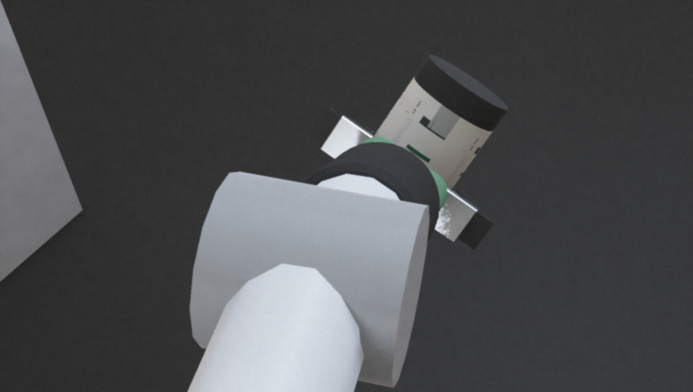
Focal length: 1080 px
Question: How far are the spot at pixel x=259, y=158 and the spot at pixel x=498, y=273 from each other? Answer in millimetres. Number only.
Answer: 442

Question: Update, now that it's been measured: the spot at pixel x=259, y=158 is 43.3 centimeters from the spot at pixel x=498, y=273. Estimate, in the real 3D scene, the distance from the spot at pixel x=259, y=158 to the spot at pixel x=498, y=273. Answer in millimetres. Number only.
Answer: 433

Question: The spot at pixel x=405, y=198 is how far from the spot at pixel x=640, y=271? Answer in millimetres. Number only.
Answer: 1241

